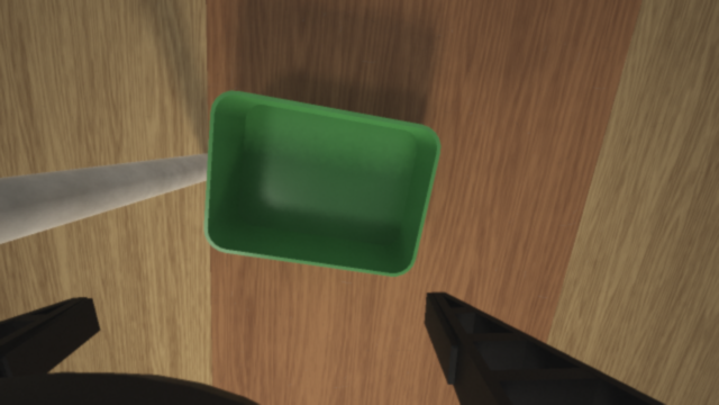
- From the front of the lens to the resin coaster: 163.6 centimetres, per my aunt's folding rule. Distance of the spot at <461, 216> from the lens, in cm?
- I'd estimate 38.9 centimetres.
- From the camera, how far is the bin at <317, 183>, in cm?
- Close to 36.9 centimetres.
